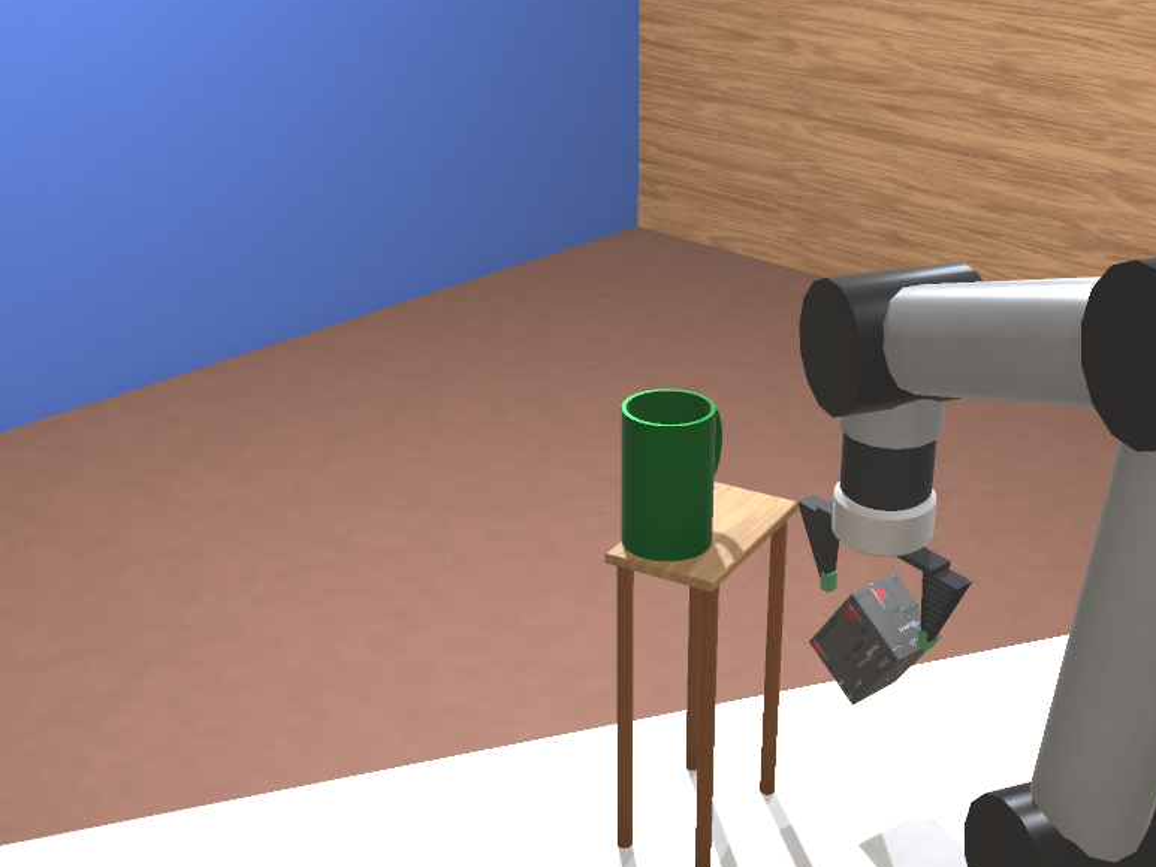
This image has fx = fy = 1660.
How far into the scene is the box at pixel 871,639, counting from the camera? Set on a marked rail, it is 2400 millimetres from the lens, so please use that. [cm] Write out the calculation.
Distance: about 240.0 cm (given)
No estimate is needed, so the answer is 240.0 cm.
